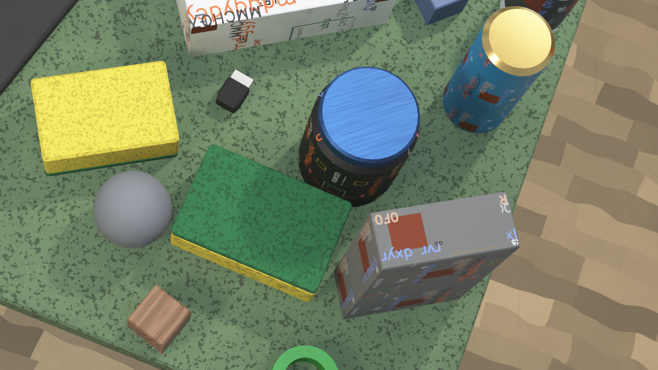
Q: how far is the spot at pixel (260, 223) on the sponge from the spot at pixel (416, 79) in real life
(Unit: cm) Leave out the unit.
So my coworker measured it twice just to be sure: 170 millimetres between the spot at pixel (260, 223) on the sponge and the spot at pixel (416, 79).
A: 17
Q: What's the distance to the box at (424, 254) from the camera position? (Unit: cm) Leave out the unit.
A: 72.9
